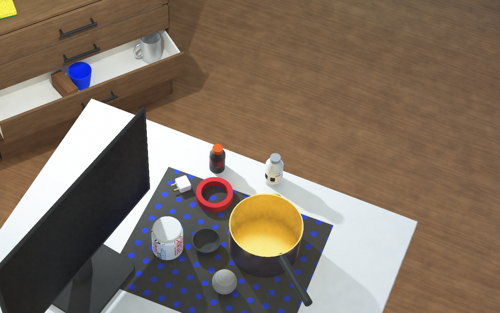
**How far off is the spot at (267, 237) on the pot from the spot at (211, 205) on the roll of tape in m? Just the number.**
0.18

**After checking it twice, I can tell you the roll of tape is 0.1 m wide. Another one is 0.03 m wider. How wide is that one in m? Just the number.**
0.13

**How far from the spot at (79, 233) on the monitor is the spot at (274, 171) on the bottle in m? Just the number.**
0.6

